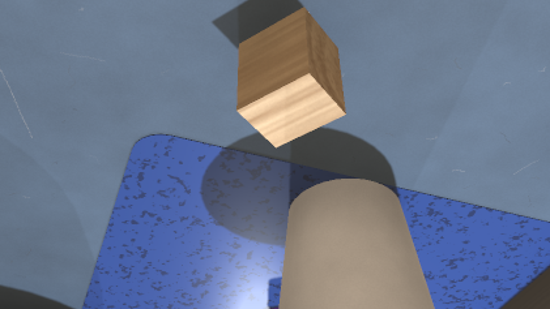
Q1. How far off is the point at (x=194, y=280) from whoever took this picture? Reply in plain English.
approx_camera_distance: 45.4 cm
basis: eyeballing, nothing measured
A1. Roughly 40.8 cm.

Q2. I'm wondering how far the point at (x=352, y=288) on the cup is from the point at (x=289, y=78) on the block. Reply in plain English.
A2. roughly 10.2 cm

